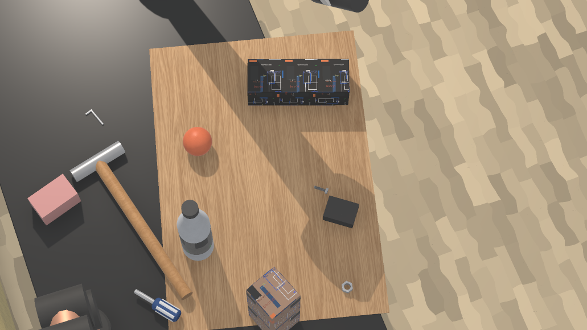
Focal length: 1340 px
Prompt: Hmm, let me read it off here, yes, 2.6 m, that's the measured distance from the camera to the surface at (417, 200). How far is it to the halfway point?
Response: 1.3 m

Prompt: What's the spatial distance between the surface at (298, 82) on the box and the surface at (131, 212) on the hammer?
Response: approx. 0.32 m

